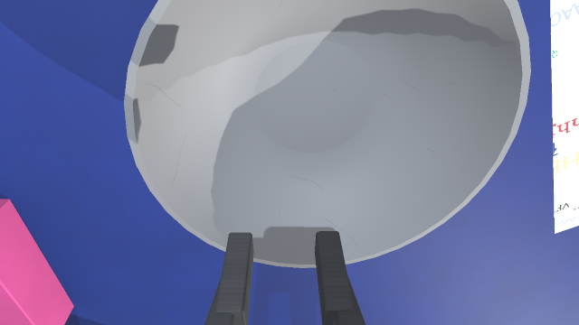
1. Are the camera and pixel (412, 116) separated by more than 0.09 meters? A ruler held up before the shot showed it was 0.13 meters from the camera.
yes
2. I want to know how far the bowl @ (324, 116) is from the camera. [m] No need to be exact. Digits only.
0.13
